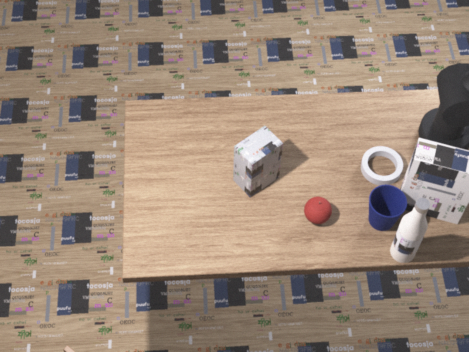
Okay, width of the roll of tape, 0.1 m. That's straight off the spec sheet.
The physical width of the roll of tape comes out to 0.1 m.
